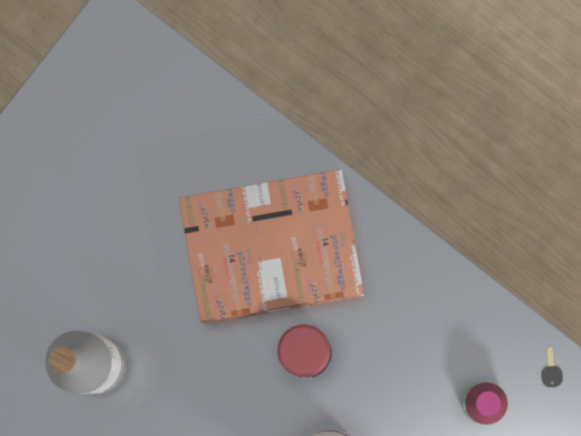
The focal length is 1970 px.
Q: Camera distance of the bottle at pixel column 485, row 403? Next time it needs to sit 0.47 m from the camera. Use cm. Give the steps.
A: Actual size ≈ 5.7 cm
Edge pixels: (462, 403), (507, 403)
Size in the image = 507 − 462 = 45 px
Distance from the camera = focal length × actual size ÷ size in the image = 1970 × 5.7 ÷ 45 = 249.5 cm
